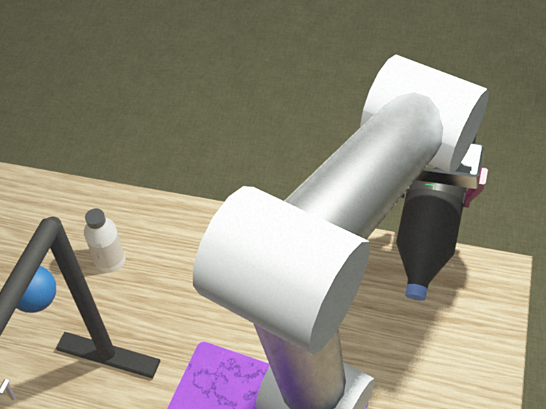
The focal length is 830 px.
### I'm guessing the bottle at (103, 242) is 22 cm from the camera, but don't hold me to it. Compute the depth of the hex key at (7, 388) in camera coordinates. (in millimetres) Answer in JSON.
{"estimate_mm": 959}

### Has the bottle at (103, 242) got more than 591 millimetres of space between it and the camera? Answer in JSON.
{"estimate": true}

